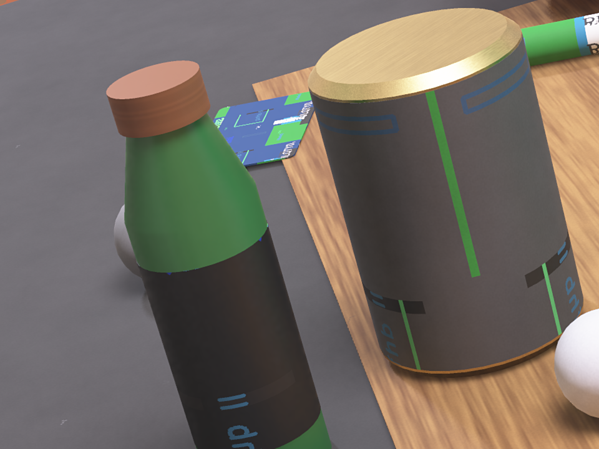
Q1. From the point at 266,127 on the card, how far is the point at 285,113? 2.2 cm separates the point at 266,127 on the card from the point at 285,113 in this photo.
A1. 2.2 cm

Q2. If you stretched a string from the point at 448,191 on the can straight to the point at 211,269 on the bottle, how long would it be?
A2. ~11.3 cm

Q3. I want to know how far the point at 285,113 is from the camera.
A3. ~132.2 cm

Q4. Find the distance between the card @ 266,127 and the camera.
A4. ~130.7 cm

